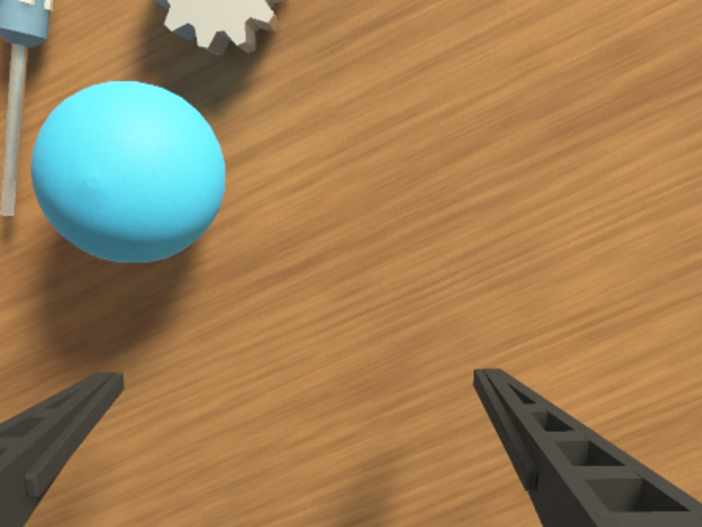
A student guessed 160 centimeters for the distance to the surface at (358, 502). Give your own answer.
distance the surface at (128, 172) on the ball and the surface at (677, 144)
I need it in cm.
14.1 centimeters
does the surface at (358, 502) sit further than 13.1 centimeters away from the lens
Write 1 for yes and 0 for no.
1
